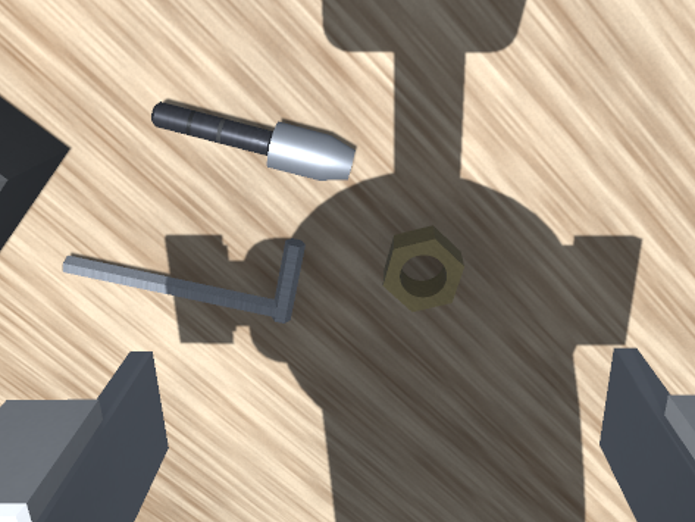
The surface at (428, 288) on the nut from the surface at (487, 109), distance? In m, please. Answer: 0.05 m
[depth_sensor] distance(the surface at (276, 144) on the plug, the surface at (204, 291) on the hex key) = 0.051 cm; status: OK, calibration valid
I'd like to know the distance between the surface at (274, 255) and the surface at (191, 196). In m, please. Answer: 0.027 m
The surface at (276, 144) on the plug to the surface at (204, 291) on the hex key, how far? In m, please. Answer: 0.051 cm can't be right. It looks like about 0.051 m.
